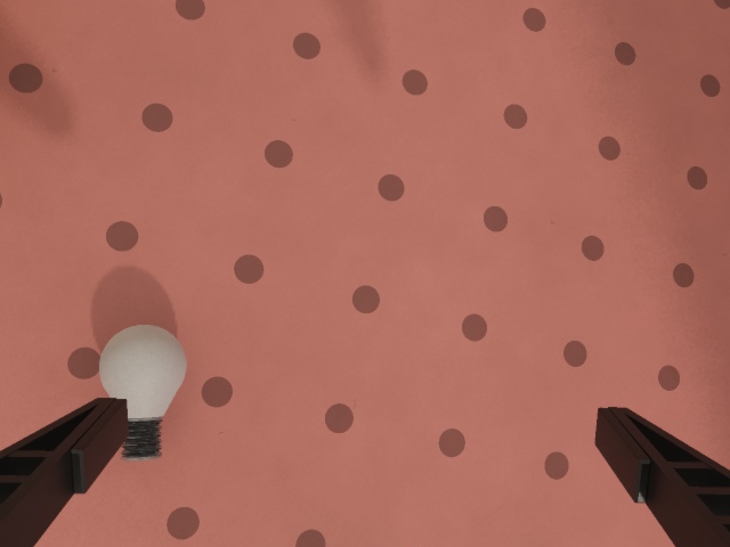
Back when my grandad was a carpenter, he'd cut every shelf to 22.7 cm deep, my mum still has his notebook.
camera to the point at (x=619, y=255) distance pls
roughly 27.5 cm
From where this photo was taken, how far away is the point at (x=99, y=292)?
roughly 22.6 cm
